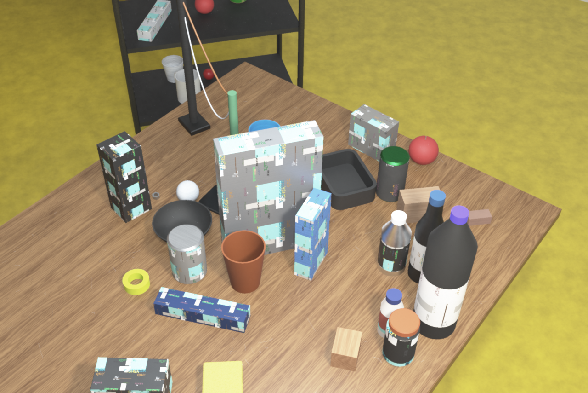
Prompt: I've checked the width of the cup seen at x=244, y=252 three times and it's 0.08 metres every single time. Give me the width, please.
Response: 0.08 metres

